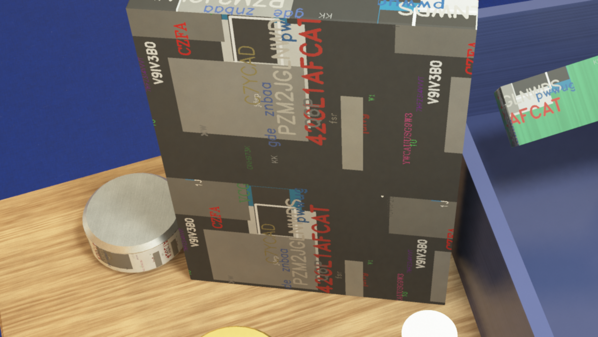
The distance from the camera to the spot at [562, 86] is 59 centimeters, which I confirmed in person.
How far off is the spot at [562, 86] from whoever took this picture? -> 59 centimeters
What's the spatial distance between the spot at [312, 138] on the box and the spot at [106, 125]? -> about 138.5 centimeters
